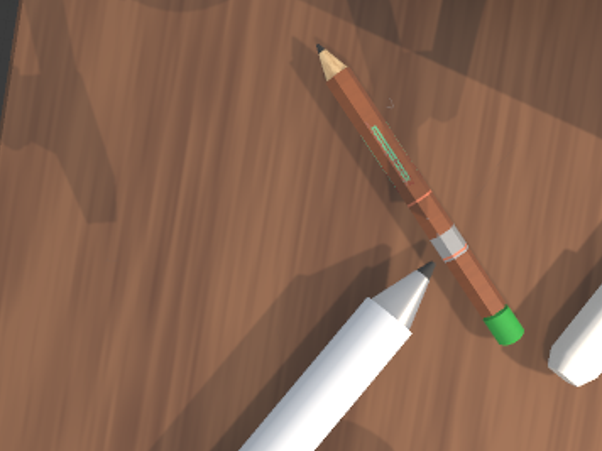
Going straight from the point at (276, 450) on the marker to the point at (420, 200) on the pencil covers 0.09 metres.
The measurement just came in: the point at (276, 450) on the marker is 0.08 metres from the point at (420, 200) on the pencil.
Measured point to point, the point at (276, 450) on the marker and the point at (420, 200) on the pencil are 0.08 metres apart.
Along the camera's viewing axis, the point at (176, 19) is 0.19 metres out.
